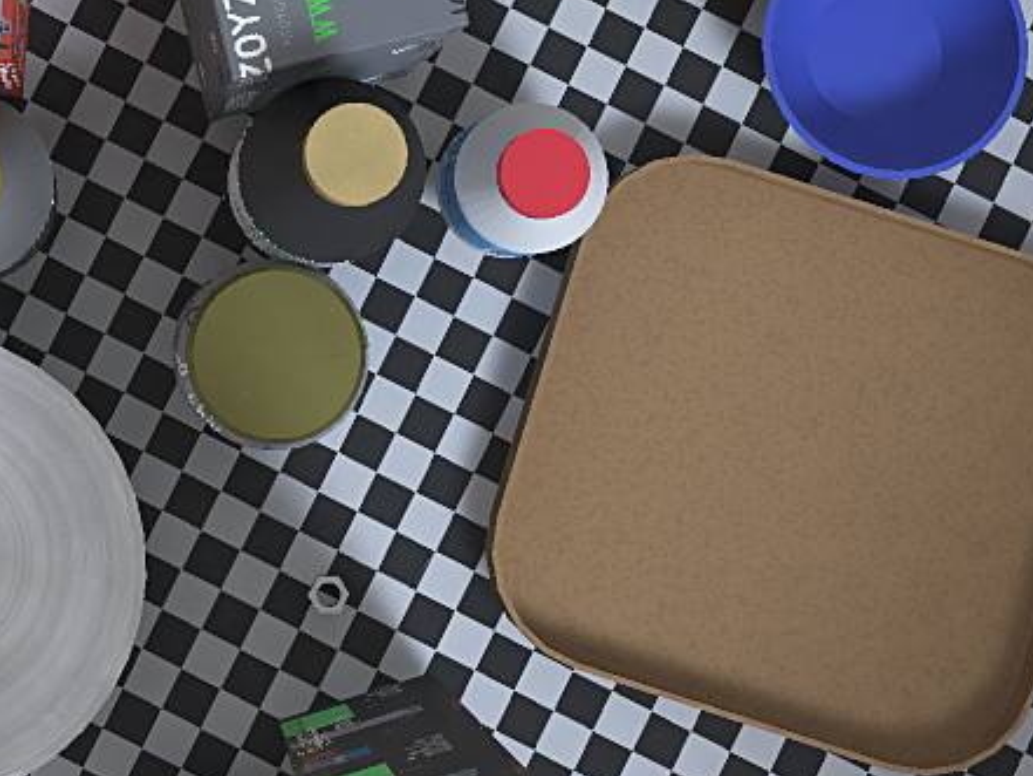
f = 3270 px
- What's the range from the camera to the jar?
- Approximately 107.7 centimetres.
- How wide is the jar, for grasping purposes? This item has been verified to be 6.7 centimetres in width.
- No need to estimate: it's 6.7 centimetres.
